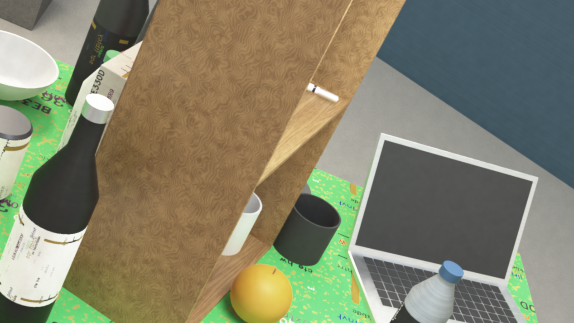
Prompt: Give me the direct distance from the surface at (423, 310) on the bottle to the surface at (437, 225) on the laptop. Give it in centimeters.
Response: 35.4

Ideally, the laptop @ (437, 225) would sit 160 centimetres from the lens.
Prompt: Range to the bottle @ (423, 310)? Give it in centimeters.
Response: 132.8

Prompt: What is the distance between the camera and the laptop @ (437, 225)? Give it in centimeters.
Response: 166.4

